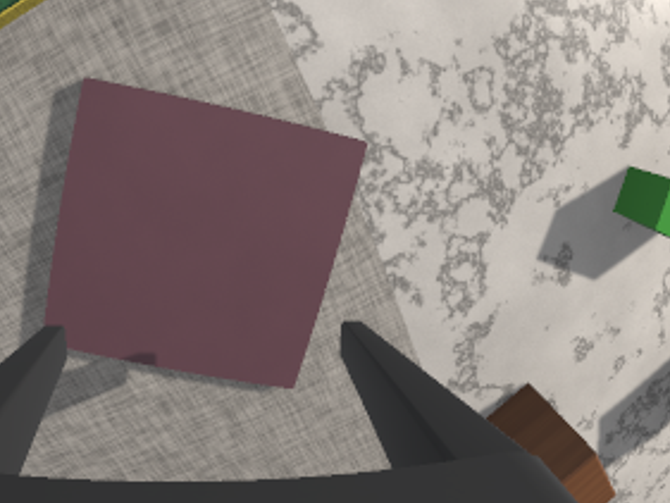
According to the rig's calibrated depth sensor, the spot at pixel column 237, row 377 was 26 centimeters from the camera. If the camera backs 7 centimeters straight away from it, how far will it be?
33 centimeters.
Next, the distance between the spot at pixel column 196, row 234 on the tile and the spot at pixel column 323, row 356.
Around 9.1 centimeters.
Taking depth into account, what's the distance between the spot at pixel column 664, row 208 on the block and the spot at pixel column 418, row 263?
Around 13.9 centimeters.
